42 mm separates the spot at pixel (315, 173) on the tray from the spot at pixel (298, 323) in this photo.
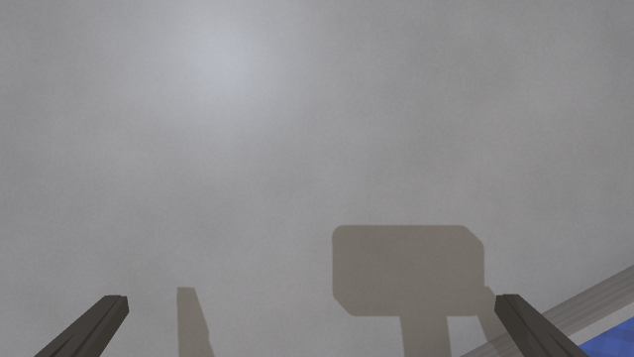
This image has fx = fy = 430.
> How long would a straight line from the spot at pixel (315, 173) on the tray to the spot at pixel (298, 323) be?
A straight line from the spot at pixel (315, 173) on the tray to the spot at pixel (298, 323) would be 42 mm long.
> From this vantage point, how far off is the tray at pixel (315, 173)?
The depth of the tray at pixel (315, 173) is 118 mm.
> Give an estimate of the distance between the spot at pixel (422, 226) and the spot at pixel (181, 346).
The spot at pixel (422, 226) and the spot at pixel (181, 346) are 74 mm apart.
